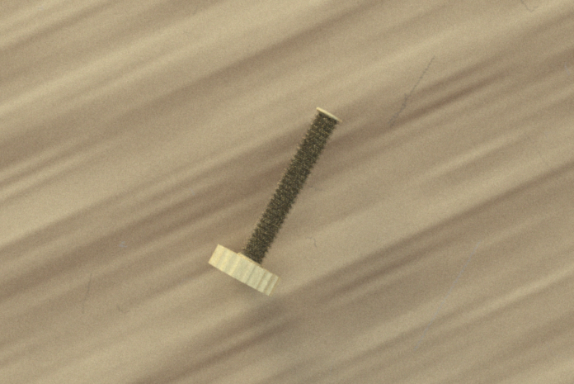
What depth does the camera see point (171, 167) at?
505 mm
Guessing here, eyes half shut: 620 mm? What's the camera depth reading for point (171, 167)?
505 mm
